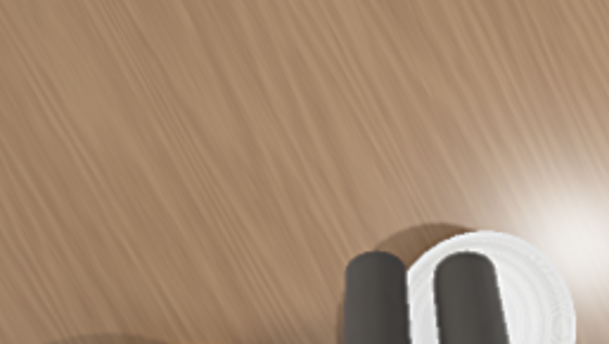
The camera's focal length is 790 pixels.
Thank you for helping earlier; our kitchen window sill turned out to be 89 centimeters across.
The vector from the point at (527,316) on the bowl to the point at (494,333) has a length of 33 centimeters.
